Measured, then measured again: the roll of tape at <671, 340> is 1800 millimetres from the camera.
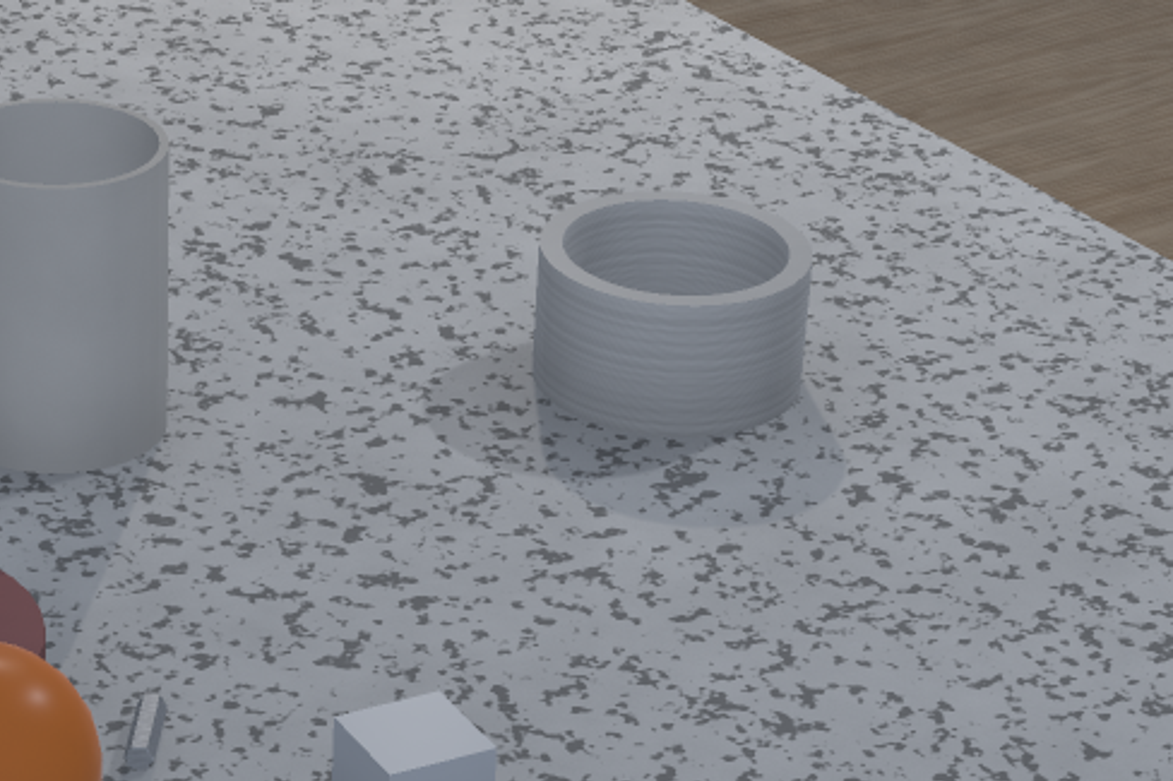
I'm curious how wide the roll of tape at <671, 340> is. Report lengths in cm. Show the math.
Distance from the camera ≈ 180.0 cm (as stated)
Endpoints: (537, 306), (806, 322)
Span in the image = √((806 − 537)² + (322 − 306)²) = 269 px
Focal length ≈ 4010 px
True span = distance from the camera × span in the image / focal length = 180.0 × 269 / 4010 = 12.1 cm
